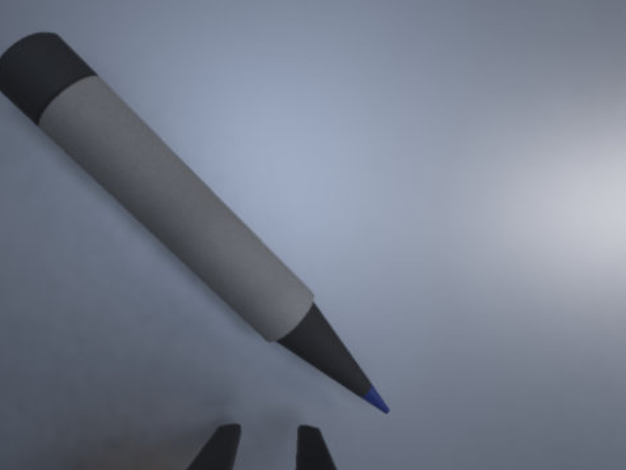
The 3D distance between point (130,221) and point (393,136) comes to 0.08 metres.
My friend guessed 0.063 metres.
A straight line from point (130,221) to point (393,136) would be 0.08 metres long.
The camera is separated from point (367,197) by 0.131 metres.
